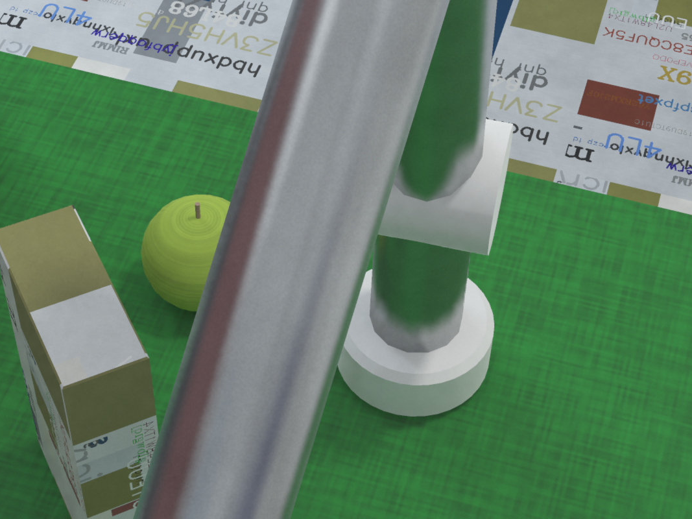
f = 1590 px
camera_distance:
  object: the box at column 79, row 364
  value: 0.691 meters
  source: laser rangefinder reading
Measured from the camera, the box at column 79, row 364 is 0.691 meters away.
